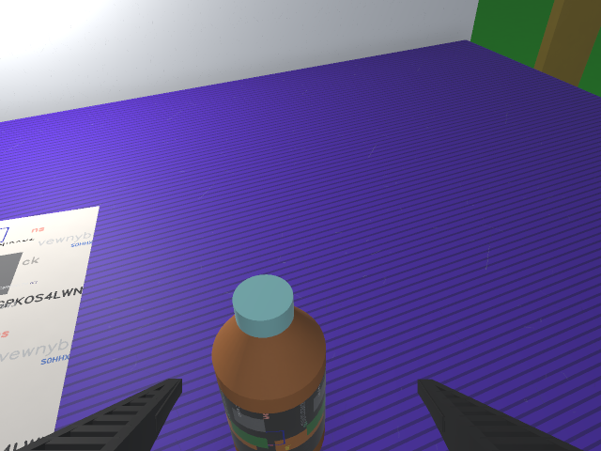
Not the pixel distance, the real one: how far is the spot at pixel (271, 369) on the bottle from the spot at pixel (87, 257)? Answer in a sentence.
That's roughly 0.3 m.
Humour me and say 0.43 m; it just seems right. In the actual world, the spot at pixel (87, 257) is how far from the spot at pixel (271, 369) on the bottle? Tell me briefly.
0.3 m or so.
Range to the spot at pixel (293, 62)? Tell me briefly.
About 0.82 m from the camera.
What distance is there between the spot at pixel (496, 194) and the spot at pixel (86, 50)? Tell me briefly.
approx 0.62 m
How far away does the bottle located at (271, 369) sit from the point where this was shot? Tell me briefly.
0.22 m, roughly.
